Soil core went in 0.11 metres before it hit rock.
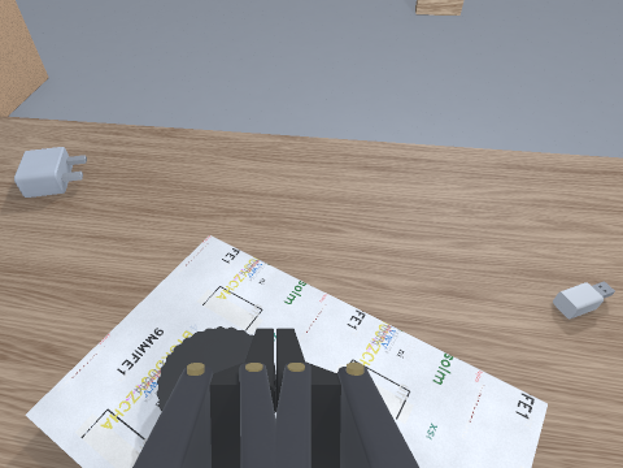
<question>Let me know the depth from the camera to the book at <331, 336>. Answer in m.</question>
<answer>0.244 metres</answer>
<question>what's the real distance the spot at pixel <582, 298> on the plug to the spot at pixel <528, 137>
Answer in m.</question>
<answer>1.433 metres</answer>
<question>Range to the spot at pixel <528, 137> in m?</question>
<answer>1.543 metres</answer>
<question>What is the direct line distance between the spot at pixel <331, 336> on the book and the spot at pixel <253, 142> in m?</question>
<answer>0.216 metres</answer>
